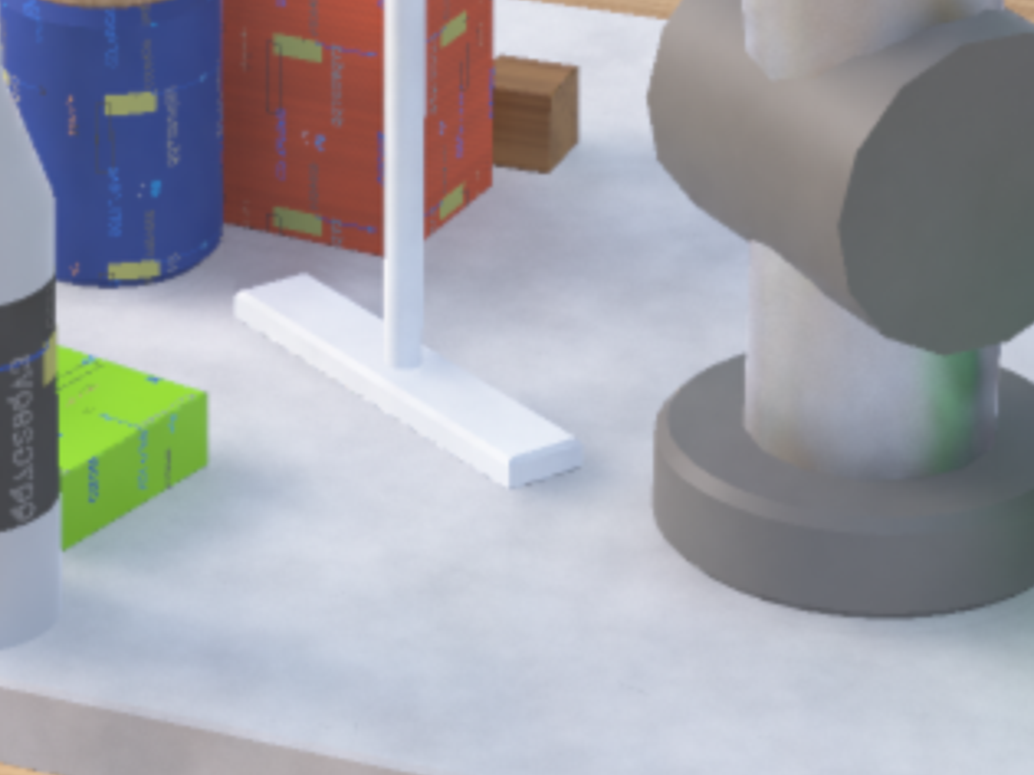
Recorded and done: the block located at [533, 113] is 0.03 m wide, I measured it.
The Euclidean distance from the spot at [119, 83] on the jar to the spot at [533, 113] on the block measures 0.18 m.
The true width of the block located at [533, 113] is 0.03 m.
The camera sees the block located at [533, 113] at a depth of 1.75 m.
